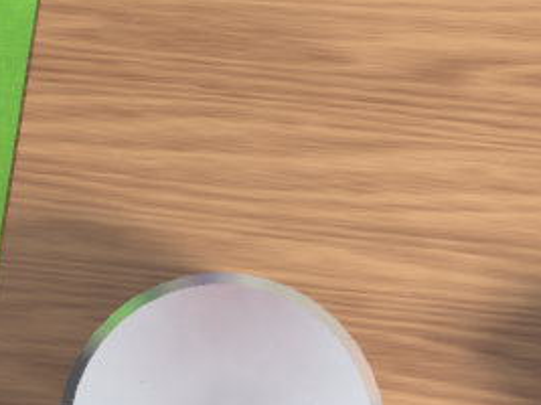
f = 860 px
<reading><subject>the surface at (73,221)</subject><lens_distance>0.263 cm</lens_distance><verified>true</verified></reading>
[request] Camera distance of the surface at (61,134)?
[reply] 0.271 m
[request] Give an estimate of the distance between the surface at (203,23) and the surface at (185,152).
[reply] 0.045 m
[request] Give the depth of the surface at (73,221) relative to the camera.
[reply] That 0.263 cm doesn't fit this picture. I'd estimate 0.263 m.
